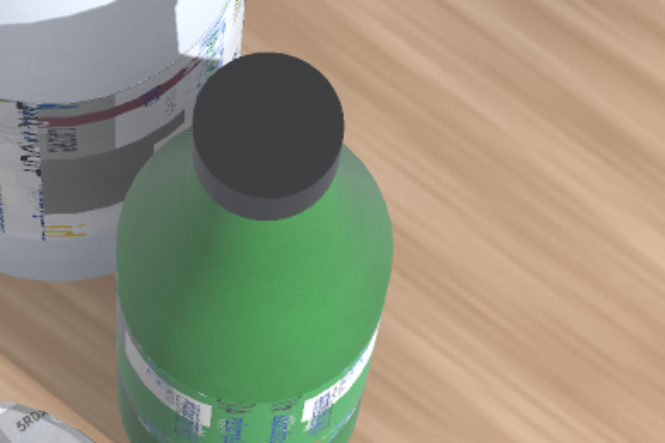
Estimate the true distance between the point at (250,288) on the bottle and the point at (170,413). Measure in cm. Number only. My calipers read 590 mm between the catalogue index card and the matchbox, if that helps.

9.3

